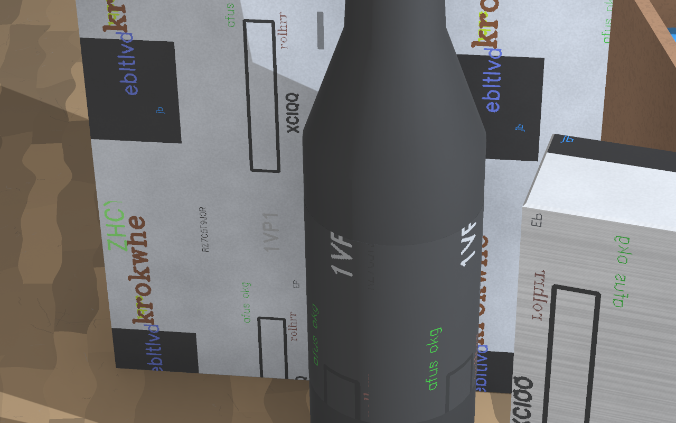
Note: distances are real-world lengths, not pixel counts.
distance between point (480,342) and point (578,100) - 4.4 inches
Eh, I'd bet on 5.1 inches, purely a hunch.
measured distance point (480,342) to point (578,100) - 4.4 inches
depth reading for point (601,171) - 17.8 inches
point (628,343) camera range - 17.9 inches
